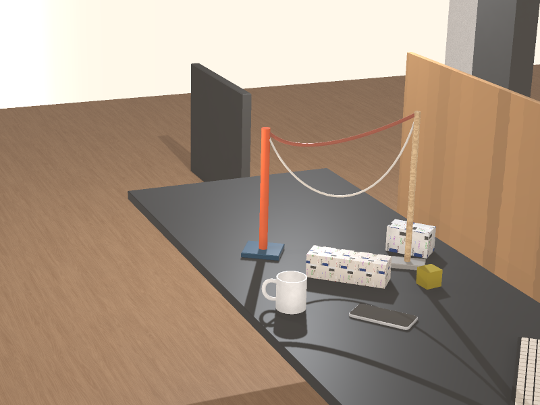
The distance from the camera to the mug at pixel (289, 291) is 282 cm.
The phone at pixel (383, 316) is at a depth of 282 cm.
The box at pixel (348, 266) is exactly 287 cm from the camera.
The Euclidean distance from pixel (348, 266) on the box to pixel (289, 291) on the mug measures 24 cm.
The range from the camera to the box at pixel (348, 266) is 287 cm.
